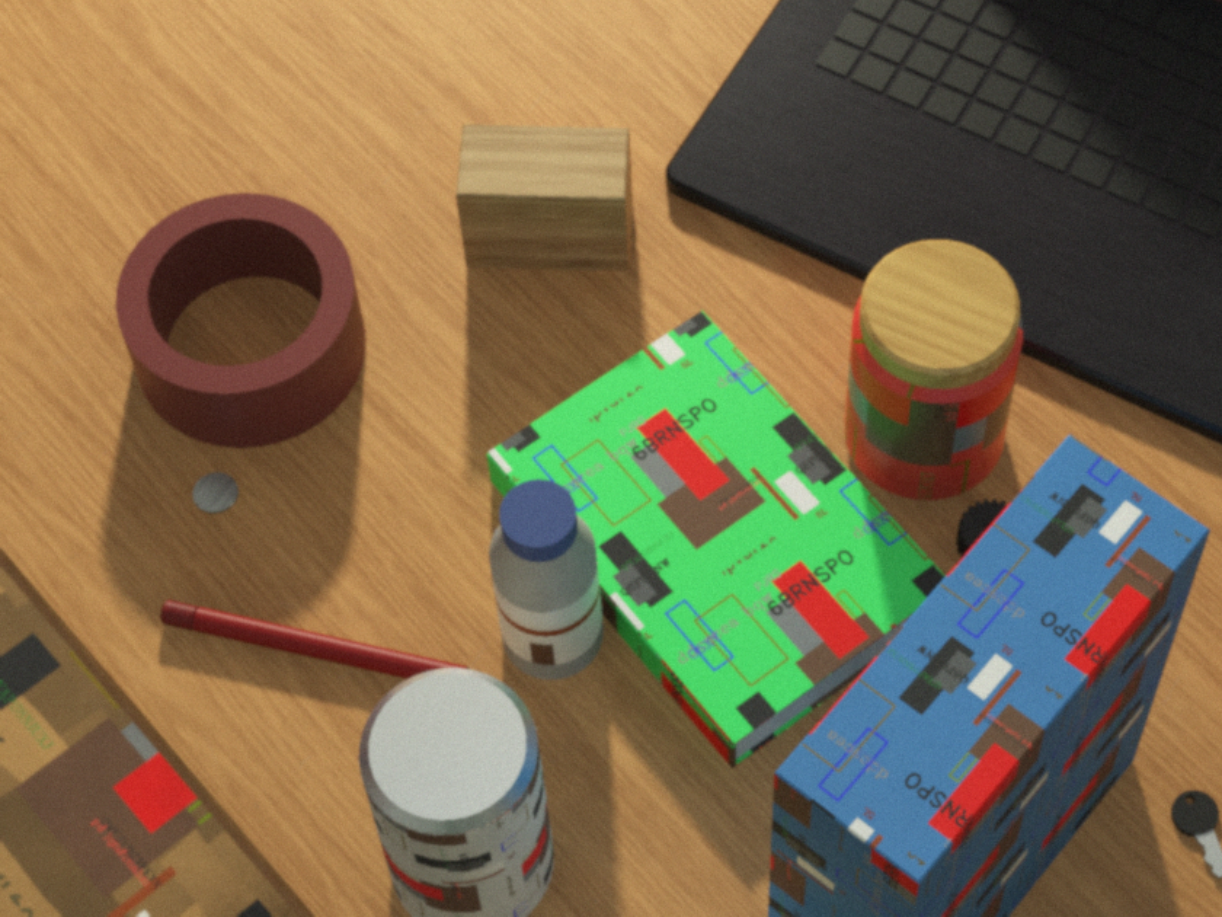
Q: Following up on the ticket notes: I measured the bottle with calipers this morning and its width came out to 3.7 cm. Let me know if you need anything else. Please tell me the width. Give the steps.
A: Physical size = 3.7 cm (as stated)
There's nothing to calculate: the width is 3.7 cm.
